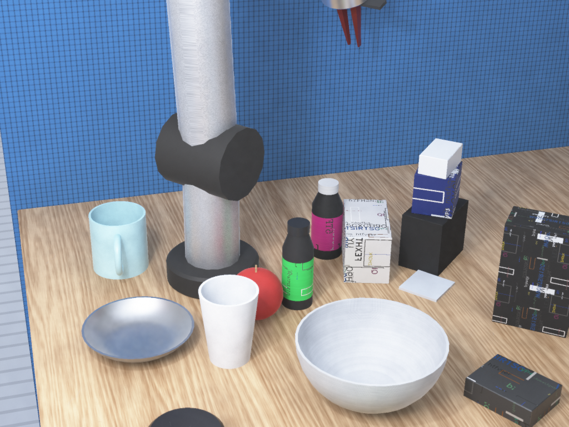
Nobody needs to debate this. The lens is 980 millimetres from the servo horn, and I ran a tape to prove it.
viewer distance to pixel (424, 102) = 1675 millimetres.
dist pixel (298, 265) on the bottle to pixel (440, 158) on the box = 252 millimetres.
